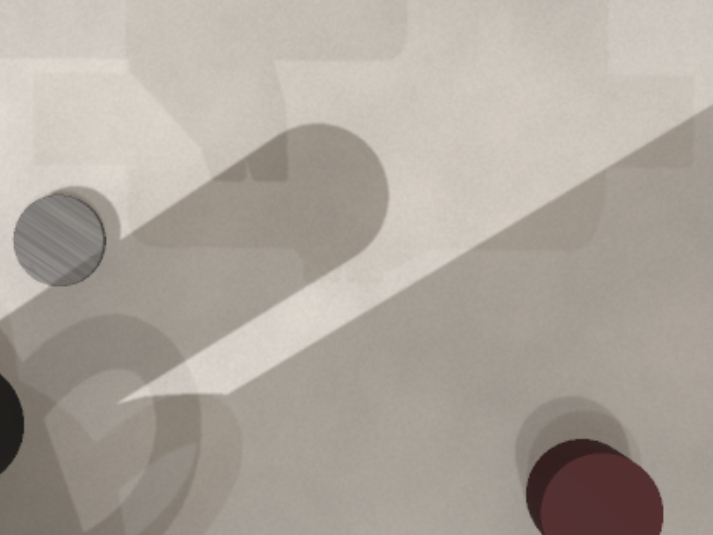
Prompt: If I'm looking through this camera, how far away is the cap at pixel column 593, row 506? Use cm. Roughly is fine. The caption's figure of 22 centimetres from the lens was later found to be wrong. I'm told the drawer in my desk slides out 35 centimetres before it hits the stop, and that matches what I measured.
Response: around 17 centimetres

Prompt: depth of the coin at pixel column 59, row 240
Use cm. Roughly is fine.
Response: around 18 centimetres

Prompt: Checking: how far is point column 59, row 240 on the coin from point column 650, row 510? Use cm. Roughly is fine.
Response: around 14 centimetres

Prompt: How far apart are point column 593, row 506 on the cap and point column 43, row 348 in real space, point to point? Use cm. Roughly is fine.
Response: around 12 centimetres

